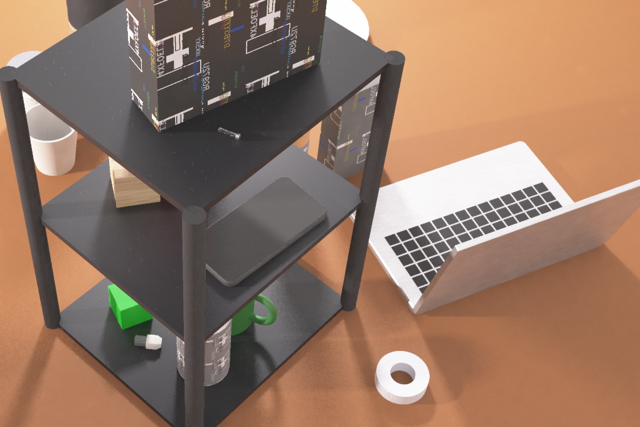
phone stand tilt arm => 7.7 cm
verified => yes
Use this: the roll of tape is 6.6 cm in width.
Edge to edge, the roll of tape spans 6.6 cm.
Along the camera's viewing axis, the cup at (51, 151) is 153 cm out.
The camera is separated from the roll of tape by 135.4 cm.
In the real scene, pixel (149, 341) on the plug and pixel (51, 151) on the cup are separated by 32.7 cm, point to point.
